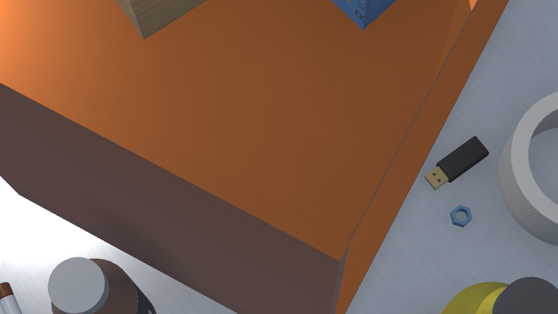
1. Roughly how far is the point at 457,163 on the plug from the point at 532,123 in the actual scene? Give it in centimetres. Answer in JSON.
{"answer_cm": 6.1}
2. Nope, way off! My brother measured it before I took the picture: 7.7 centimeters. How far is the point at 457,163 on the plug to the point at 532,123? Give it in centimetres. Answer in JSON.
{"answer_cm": 7.7}
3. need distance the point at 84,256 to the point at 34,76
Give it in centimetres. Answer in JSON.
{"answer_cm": 40.8}
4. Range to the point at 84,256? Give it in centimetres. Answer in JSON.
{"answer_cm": 88.3}
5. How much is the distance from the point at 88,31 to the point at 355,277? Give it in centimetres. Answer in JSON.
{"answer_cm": 42.4}
